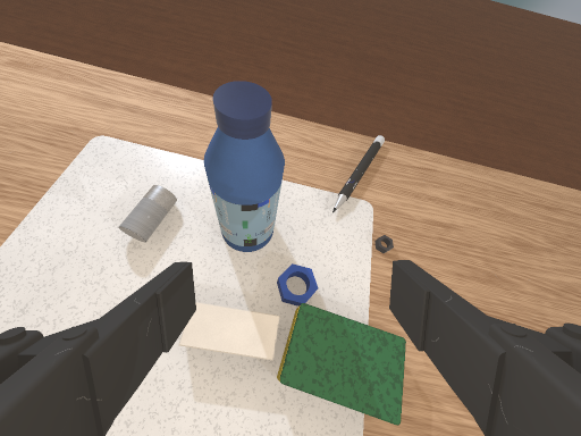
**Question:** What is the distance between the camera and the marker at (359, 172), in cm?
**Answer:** Roughly 30.1 centimetres.

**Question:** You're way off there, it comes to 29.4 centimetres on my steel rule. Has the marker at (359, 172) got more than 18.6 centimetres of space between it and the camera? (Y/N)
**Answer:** Y

